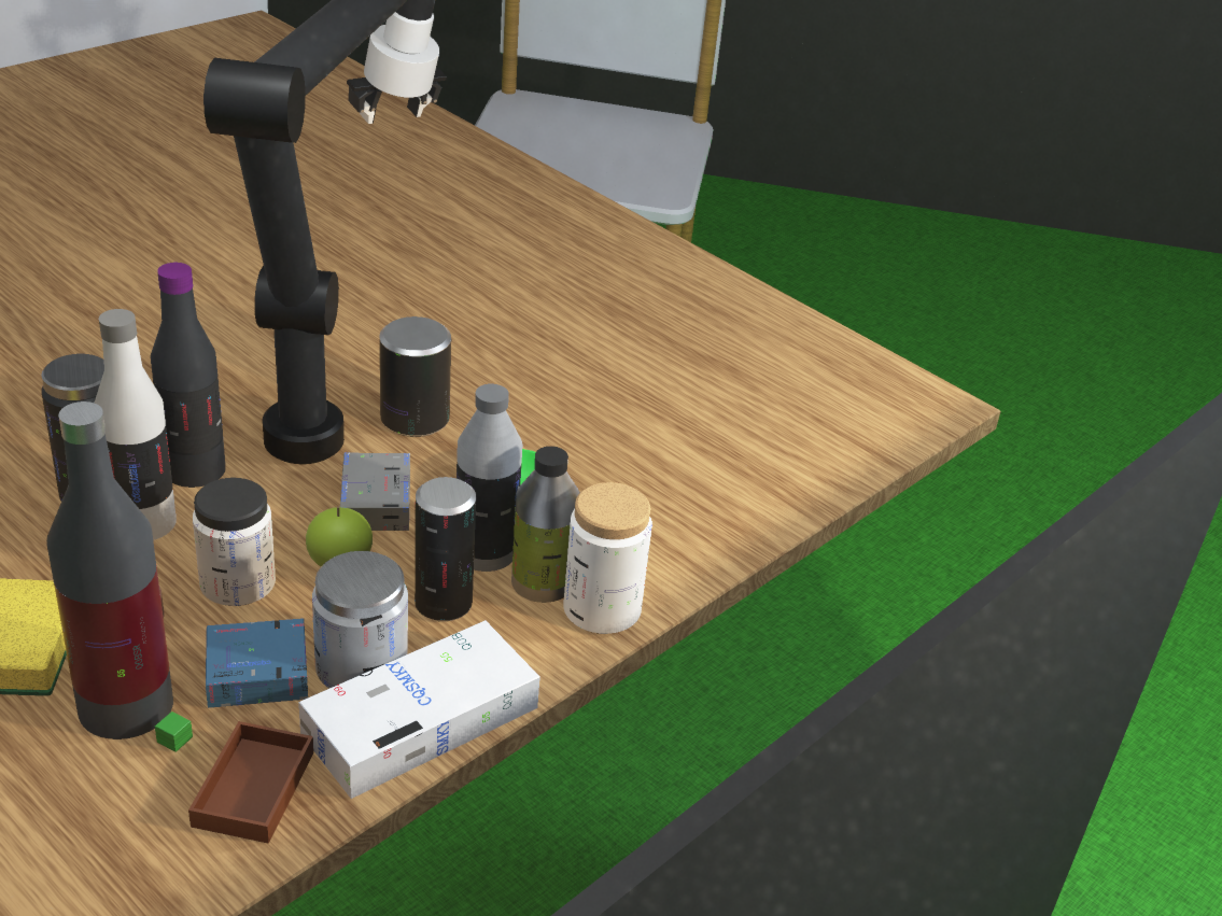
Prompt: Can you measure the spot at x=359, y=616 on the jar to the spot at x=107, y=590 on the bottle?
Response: 20 cm

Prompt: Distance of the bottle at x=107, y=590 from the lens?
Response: 115.2 cm

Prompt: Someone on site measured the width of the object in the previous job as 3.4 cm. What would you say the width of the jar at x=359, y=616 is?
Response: 7.7 cm

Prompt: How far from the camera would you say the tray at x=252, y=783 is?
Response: 122.1 cm

